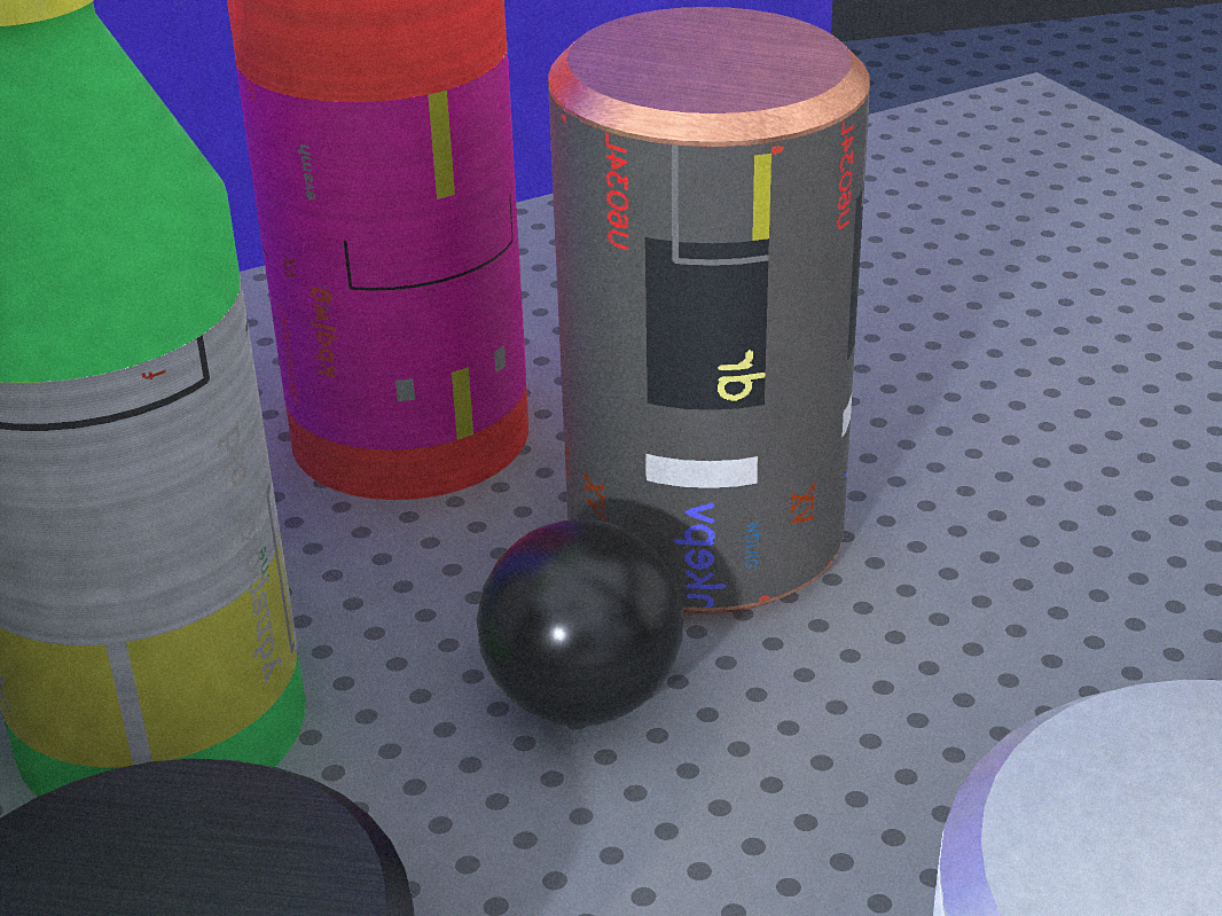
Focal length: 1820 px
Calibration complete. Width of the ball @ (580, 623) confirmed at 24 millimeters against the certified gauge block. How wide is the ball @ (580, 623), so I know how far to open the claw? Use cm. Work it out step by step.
True size ≈ 2.4 cm, as given
Answer: 2.4 cm
